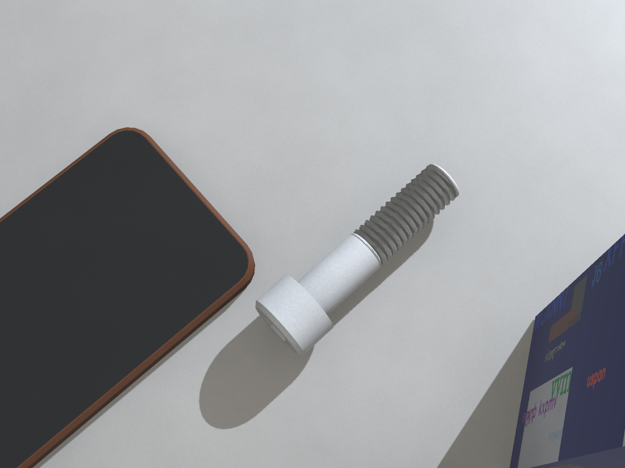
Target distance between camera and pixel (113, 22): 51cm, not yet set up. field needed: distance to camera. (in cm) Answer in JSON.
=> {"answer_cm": 37.1}
